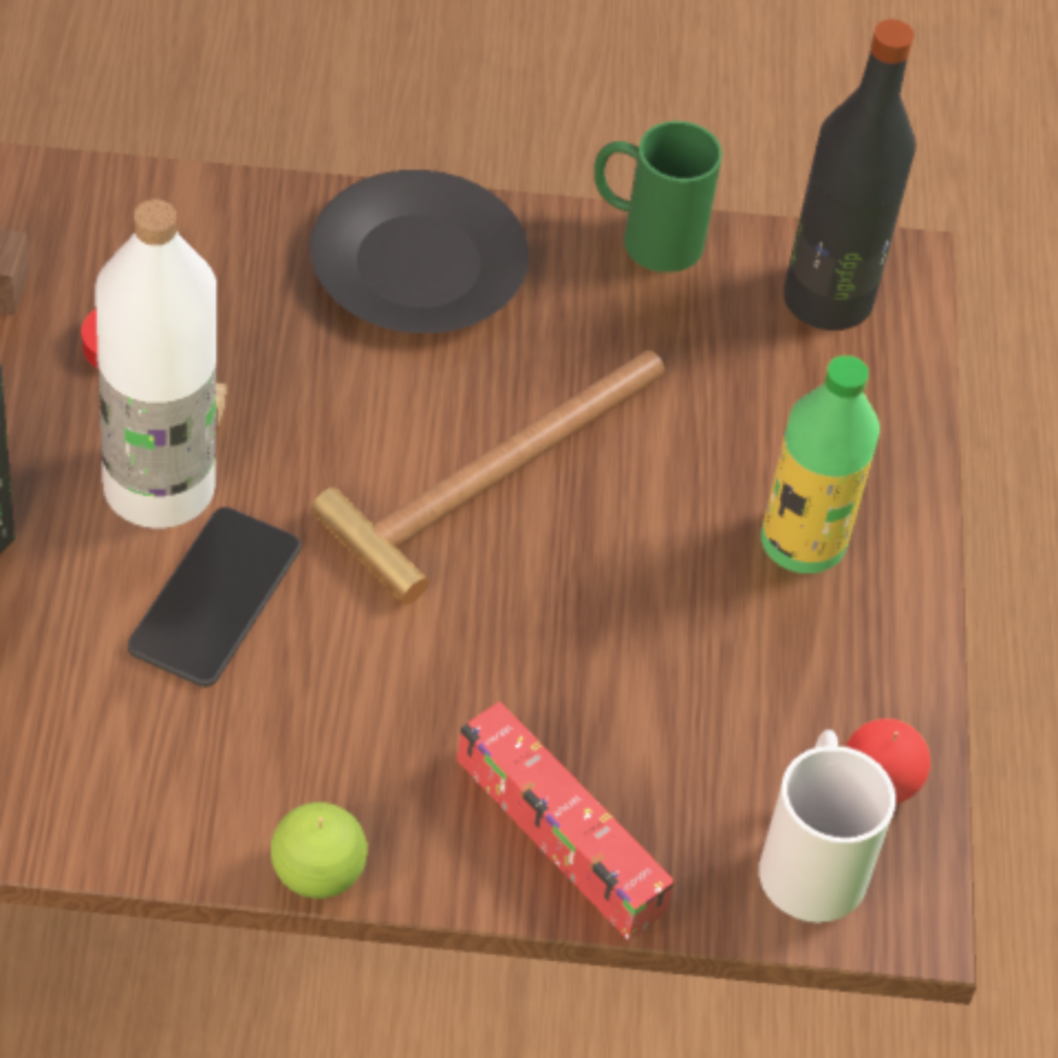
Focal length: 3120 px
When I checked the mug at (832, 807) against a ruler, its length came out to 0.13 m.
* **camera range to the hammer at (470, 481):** 2.5 m
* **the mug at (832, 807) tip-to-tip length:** 0.13 m
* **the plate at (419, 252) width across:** 0.18 m
